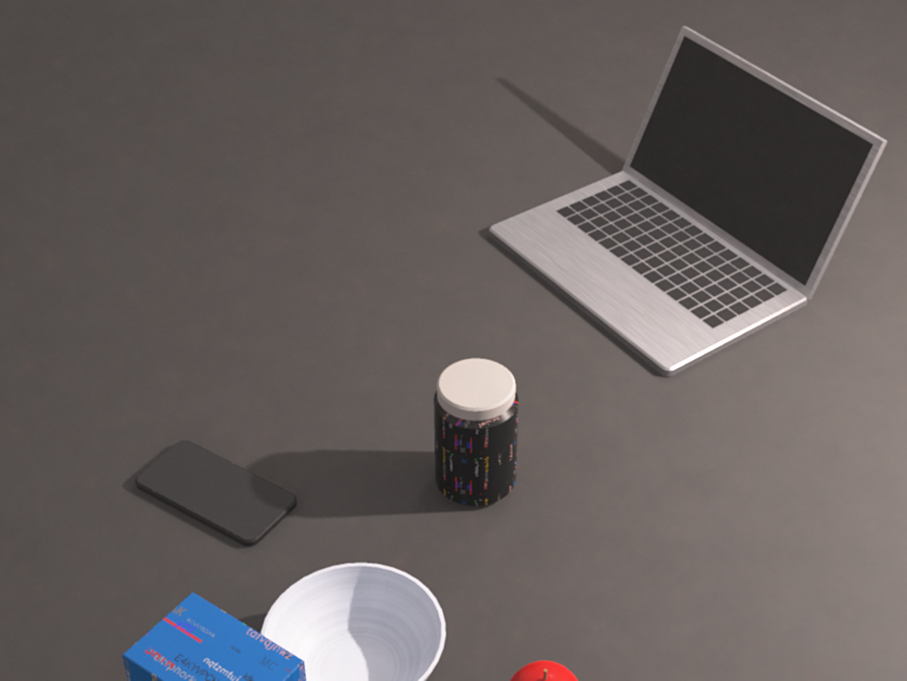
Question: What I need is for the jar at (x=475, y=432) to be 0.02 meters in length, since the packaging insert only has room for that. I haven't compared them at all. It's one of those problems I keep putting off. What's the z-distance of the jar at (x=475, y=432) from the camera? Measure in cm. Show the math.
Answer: Real span ≈ 13.3 cm
Edge pixels: (476, 359), (476, 505)
Apparent span = 505 - 359 = 146 px
Focal length ≈ 1430 px
Distance = focal length × real span / apparent span = 1430 × 13.3 / 146 = 130.3 cm
